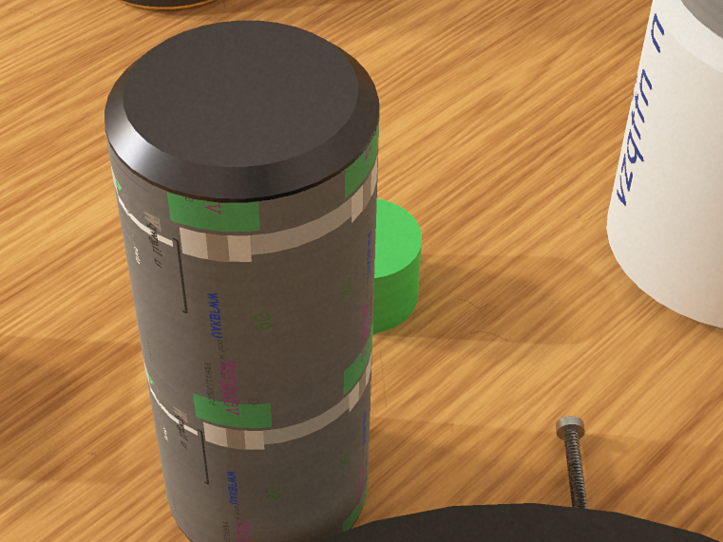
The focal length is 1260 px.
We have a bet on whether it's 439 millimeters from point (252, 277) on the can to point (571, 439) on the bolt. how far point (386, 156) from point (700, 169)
They're about 123 millimeters apart.
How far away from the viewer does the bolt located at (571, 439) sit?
342 millimeters.
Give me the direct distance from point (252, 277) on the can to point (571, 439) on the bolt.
The distance is about 136 millimeters.
